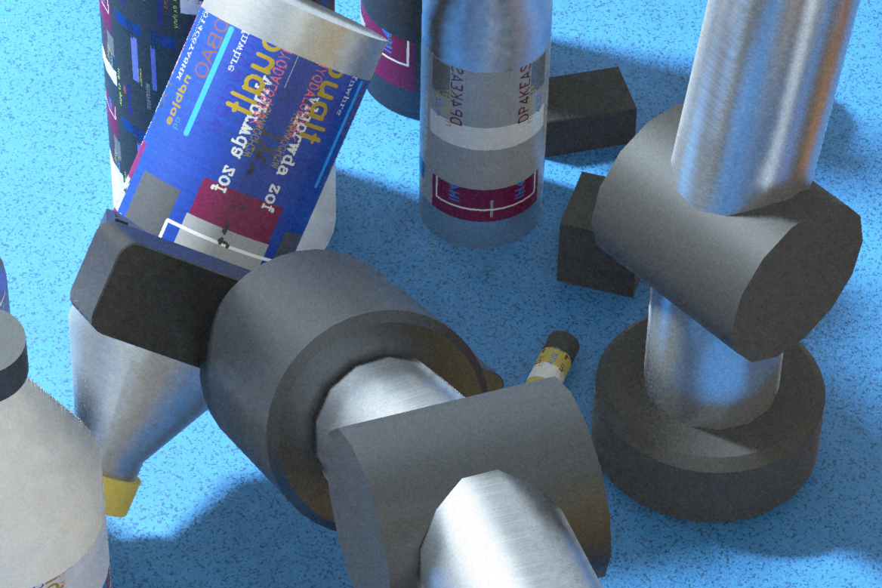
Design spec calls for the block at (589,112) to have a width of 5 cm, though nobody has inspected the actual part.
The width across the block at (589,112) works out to 4 cm.
